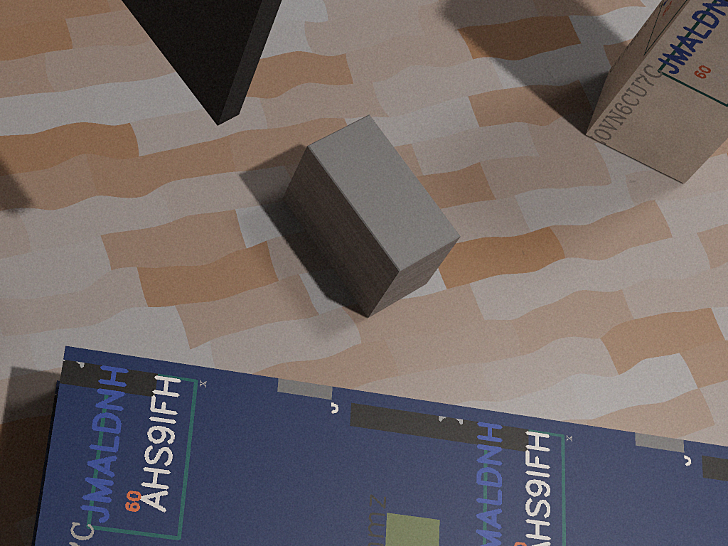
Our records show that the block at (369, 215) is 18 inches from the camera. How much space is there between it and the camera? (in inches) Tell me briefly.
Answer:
Using the given value, 18 inches.
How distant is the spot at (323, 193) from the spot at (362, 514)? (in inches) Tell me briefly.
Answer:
Straight line: 4.1 inches.
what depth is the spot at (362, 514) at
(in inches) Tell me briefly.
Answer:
The camera is 16.7 inches from the spot at (362, 514).
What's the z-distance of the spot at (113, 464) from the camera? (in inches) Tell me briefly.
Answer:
The depth is 16.1 inches.
